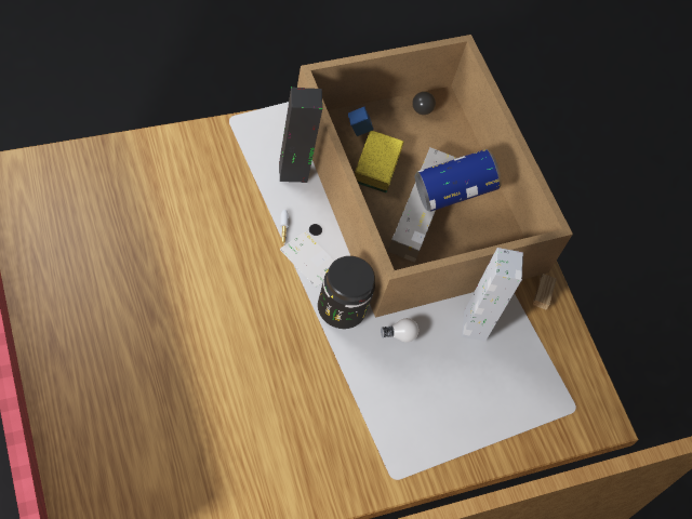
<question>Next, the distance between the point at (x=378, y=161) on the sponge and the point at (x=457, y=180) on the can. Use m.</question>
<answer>0.16</answer>
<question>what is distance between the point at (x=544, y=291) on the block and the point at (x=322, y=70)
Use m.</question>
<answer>0.49</answer>
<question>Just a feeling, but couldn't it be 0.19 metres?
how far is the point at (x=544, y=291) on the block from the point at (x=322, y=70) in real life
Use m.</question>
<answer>0.49</answer>
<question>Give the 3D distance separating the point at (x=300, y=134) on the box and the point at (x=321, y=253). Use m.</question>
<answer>0.19</answer>
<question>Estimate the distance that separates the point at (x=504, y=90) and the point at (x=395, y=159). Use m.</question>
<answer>1.31</answer>
